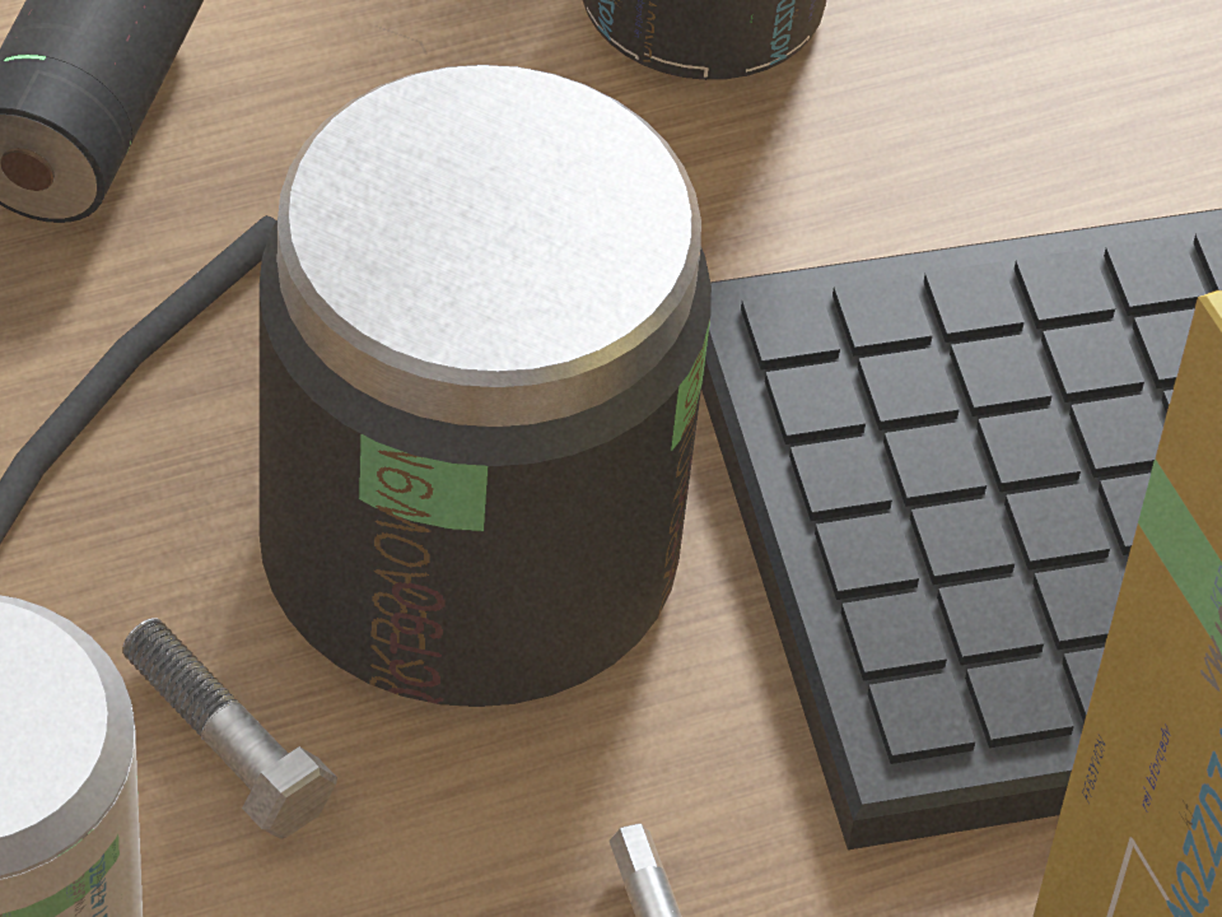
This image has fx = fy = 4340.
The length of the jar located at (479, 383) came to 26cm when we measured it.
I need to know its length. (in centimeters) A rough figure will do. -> 26cm
